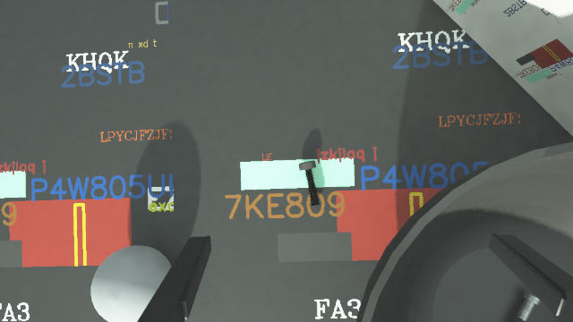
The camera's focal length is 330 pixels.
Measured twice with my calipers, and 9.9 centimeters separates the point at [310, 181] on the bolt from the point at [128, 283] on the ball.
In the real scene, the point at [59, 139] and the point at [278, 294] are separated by 15.4 centimeters, point to point.
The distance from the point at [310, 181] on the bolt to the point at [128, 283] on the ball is 9.9 centimeters.
